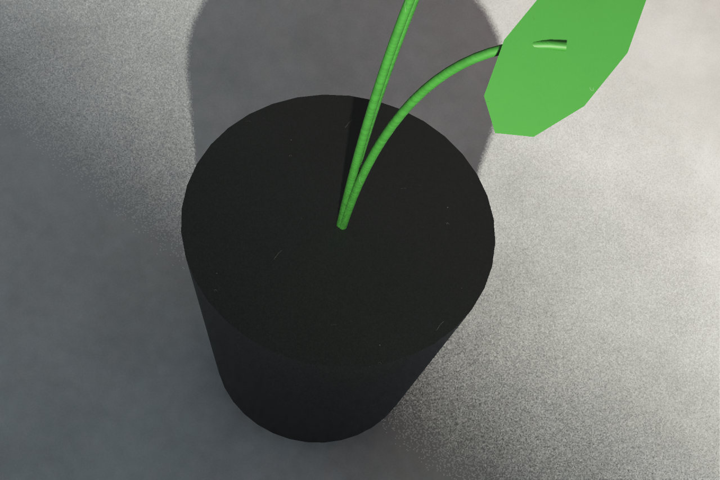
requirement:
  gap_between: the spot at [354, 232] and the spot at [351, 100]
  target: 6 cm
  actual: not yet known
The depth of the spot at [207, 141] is 104.8 cm.
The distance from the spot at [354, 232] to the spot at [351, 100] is 7.2 cm.
